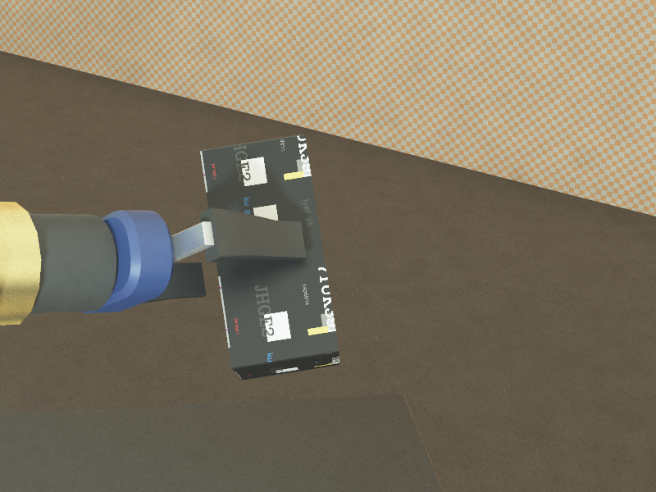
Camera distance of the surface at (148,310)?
About 267.3 centimeters.

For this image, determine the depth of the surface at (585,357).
About 260.8 centimeters.

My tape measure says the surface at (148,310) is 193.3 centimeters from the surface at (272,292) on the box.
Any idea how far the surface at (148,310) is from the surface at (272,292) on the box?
193.3 centimeters.

